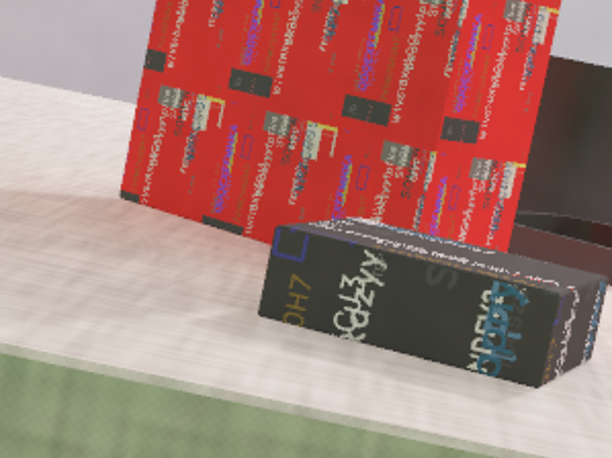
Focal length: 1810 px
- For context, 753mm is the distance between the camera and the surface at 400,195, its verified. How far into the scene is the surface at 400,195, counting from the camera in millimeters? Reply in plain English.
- 753mm.
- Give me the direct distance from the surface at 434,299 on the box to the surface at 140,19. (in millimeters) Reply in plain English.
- Straight line: 3829mm.
